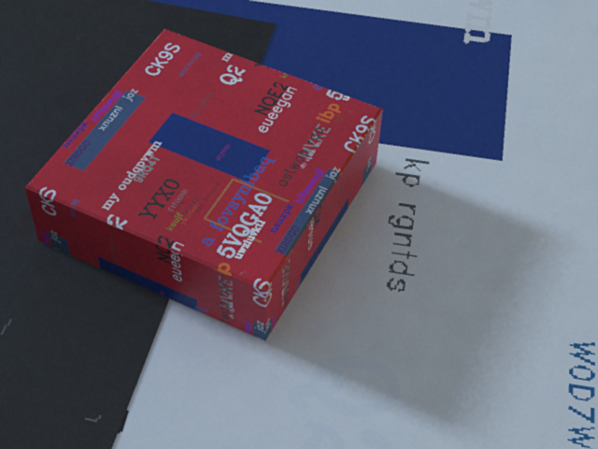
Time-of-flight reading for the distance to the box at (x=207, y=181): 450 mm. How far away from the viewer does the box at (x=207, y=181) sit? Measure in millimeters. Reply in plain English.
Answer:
The box at (x=207, y=181) is at a depth of 450 mm.
